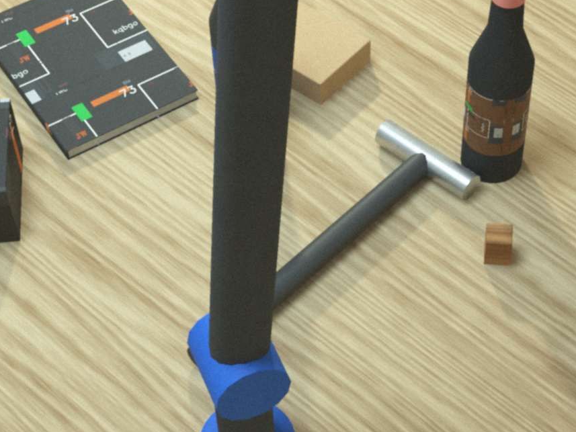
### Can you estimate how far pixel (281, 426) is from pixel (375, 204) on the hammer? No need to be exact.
Close to 10 inches.

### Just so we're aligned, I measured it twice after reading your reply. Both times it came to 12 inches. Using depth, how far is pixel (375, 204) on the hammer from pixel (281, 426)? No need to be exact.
I get 12 inches.

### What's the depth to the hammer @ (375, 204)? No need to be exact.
It's 63 inches away.

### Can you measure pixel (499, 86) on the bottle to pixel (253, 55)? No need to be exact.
I get 23 inches.

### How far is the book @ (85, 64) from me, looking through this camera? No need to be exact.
The camera is 70 inches from the book @ (85, 64).

